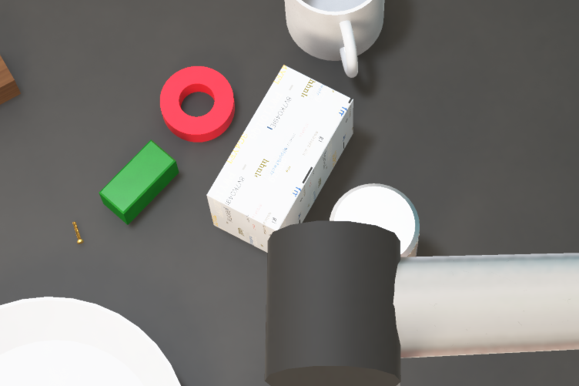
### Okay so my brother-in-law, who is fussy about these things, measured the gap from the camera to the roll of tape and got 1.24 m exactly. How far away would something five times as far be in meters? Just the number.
6.2

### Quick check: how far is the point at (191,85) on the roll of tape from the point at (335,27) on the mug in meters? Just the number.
0.12

